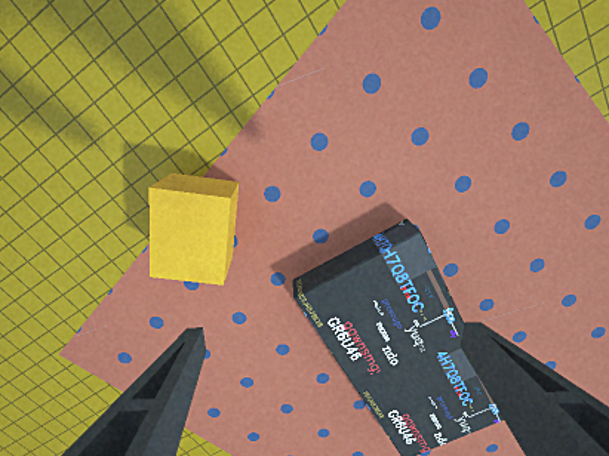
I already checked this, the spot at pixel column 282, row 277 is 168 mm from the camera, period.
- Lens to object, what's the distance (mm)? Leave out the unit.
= 168
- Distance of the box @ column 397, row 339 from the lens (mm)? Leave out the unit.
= 162
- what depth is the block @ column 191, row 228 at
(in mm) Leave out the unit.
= 128
